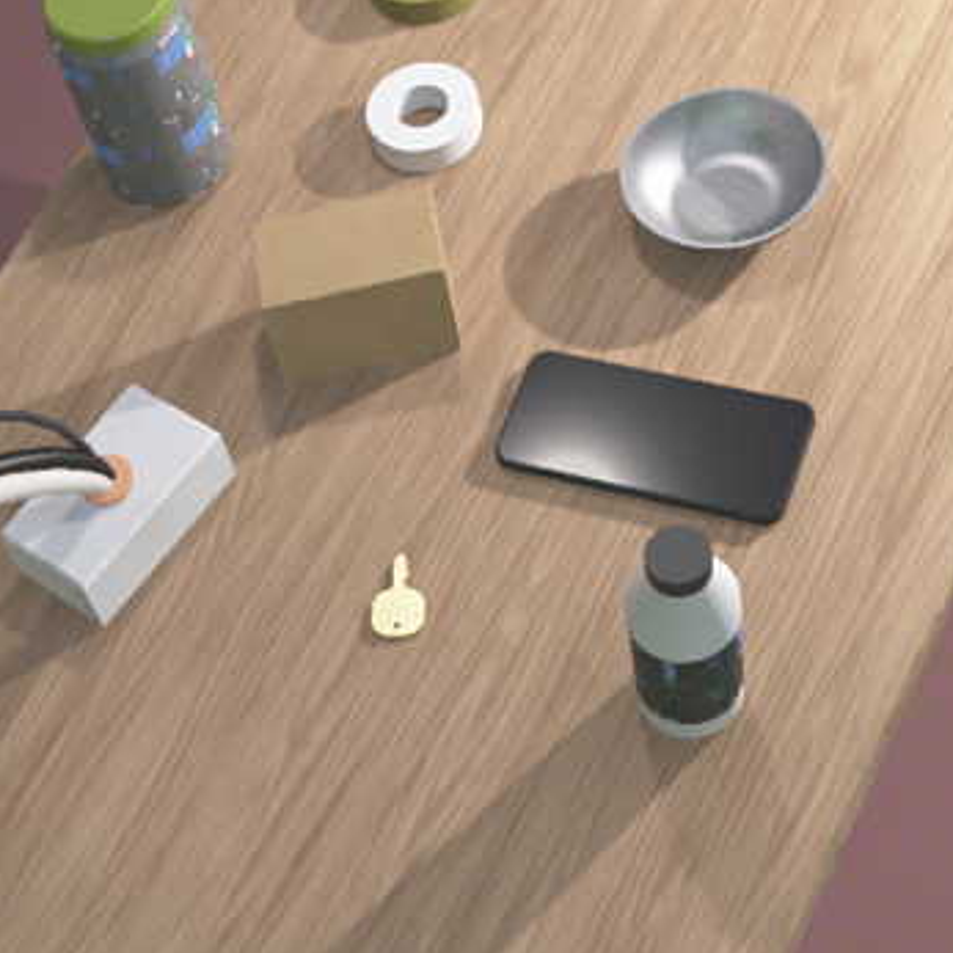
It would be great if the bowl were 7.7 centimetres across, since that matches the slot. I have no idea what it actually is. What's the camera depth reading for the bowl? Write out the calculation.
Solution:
Actual size: about 10.9 cm
Edge pixels: (621, 170), (827, 170)
Apparent size = 827 - 621 = 206 px
Focal length: about 2270 px
Depth = focal length * actual size / apparent size = 2270 * 10.9 / 206 = 120.1 cm
